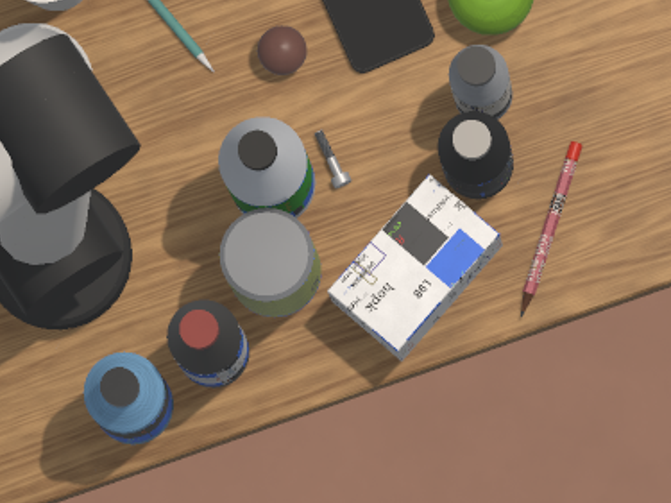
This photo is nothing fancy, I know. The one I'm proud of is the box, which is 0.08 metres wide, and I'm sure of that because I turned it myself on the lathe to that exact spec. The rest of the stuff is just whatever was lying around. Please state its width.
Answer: 0.08 metres.
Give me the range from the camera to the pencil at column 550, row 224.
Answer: 5.57 metres.
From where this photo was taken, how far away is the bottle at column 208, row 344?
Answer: 5.41 metres.
